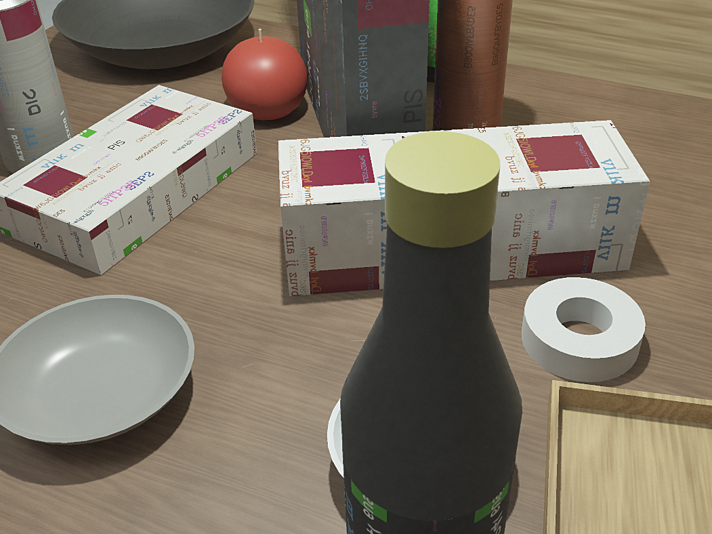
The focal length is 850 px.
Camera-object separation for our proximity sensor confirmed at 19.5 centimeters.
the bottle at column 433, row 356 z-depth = 24.2 centimeters
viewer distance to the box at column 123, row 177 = 57.2 centimeters
